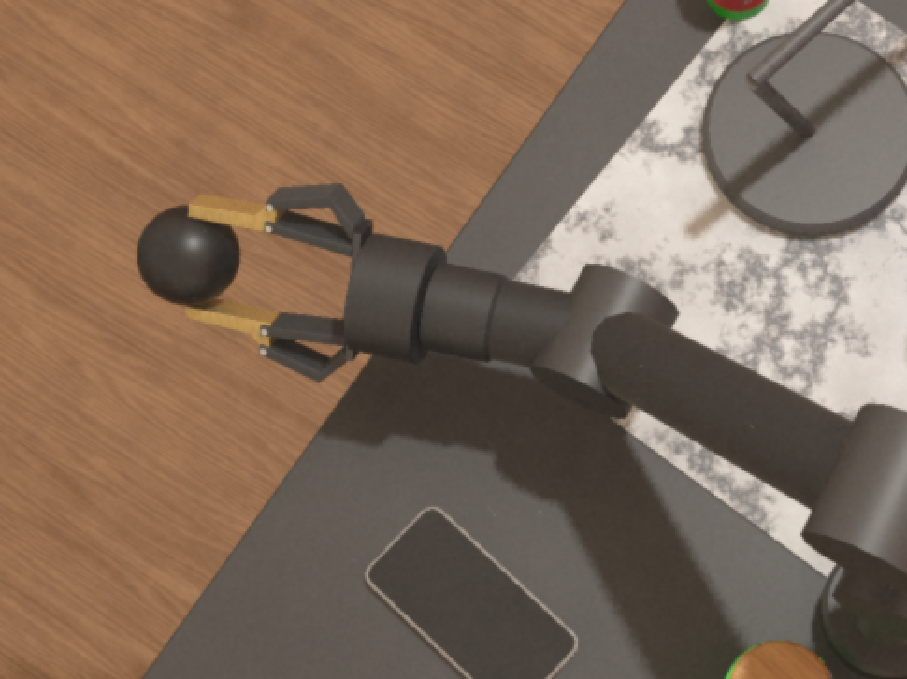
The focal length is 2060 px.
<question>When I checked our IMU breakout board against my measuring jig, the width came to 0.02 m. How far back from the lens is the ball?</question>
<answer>~1.33 m</answer>
